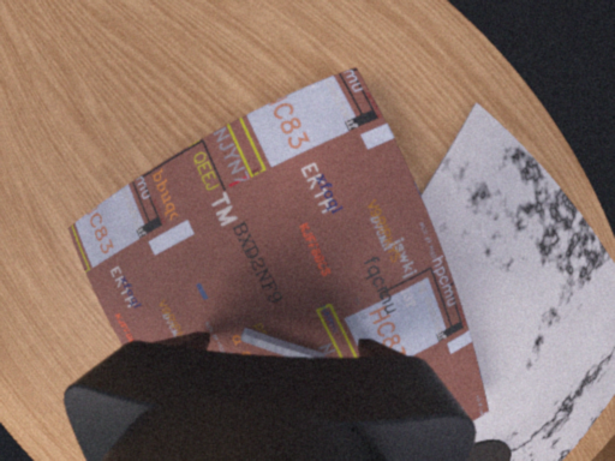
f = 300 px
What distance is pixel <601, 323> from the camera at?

about 15.9 cm

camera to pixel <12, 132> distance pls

about 15.2 cm

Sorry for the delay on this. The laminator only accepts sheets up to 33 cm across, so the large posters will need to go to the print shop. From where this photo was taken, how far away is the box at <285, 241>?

about 13.1 cm

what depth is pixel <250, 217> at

about 13.1 cm

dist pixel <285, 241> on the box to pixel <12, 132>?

about 24.4 cm

